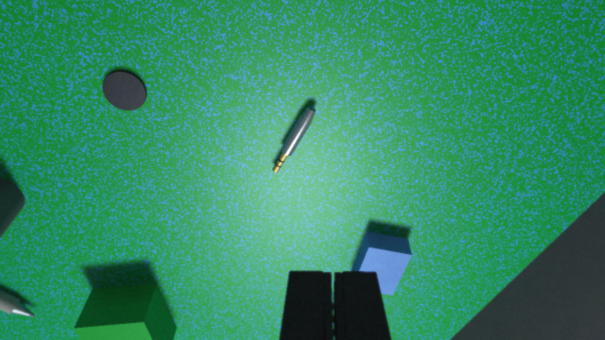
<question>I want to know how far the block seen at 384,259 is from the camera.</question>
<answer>29.4 cm.</answer>
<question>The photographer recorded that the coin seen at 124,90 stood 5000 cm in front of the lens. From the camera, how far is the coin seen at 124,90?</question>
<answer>Roughly 24.8 cm. The 5000 cm figure must have the wrong number or unit.</answer>
